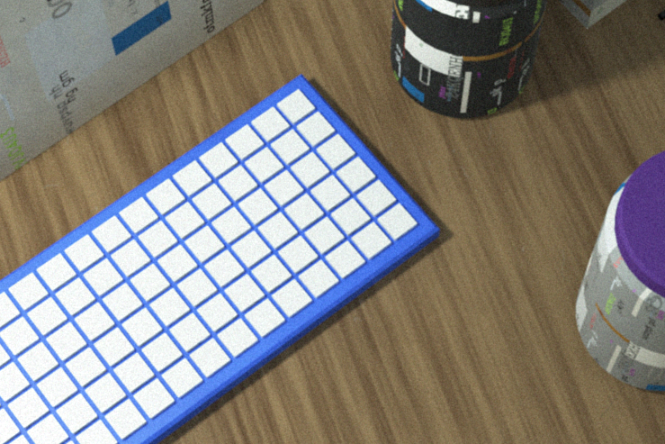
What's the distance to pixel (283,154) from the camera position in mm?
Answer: 936
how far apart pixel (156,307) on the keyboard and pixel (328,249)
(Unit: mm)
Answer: 102
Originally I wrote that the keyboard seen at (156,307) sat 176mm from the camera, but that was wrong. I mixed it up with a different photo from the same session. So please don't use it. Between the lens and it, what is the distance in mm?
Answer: 897
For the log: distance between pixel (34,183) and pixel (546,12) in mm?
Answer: 330
